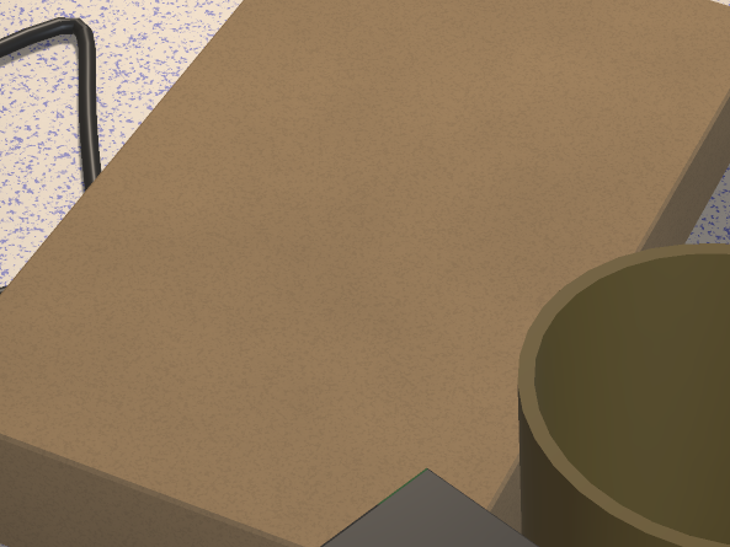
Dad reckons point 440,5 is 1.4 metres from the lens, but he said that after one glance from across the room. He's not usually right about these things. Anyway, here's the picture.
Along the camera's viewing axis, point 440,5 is 0.733 metres out.
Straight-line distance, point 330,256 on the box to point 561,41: 0.102 metres.
